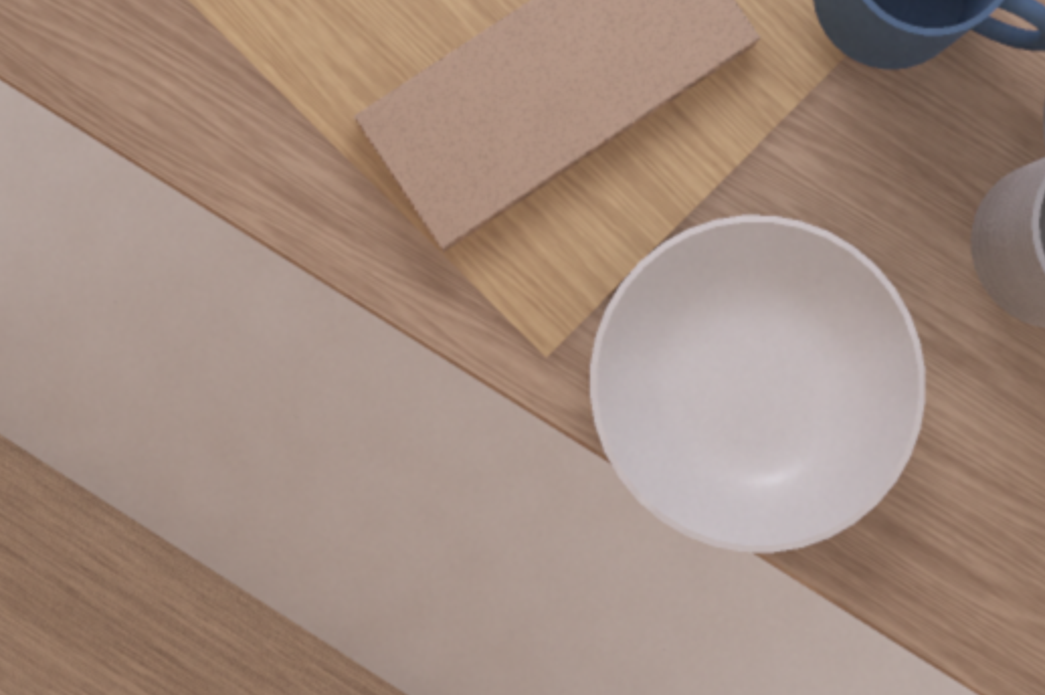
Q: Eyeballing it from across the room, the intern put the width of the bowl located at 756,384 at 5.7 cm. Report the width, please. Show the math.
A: Distance ≈ 84.8 cm
Endpoints: (591, 383), (924, 383)
Span in the image = 924 − 591 = 333 px
Focal length ≈ 1870 px
Actual span = distance × span in the image ÷ focal length = 84.8 × 333 ÷ 1870 = 15.1 cm
